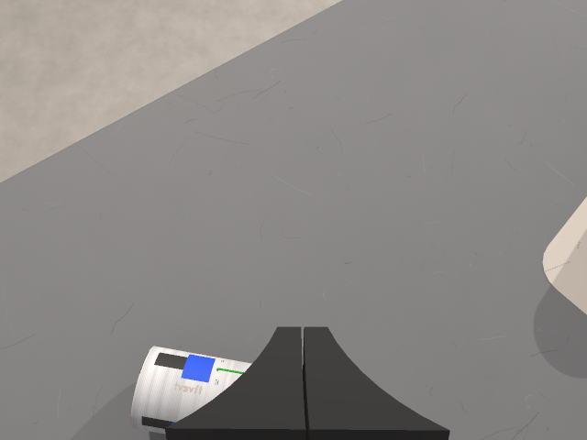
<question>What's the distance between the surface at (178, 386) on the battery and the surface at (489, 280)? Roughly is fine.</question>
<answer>12 cm</answer>
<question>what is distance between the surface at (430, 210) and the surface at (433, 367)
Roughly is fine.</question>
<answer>6 cm</answer>
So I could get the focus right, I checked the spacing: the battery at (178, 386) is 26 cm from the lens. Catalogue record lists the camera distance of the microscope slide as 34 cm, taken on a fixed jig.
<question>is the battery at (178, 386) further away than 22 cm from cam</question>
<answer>yes</answer>
